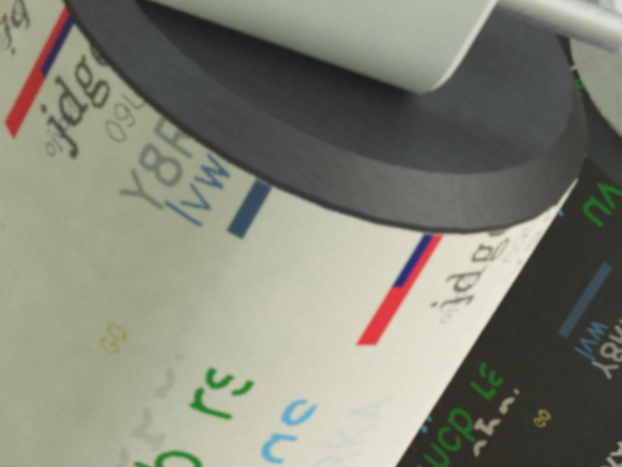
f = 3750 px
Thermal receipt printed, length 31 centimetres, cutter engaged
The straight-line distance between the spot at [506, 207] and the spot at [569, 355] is 28.8 centimetres.
